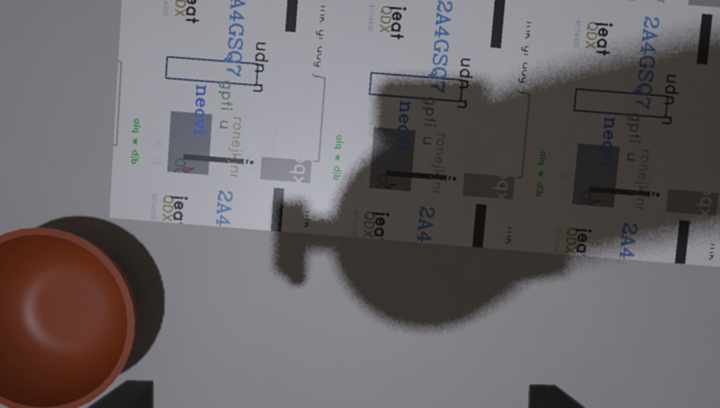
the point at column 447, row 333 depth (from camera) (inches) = 8.8
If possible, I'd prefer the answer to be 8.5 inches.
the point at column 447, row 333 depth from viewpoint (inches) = 8.8
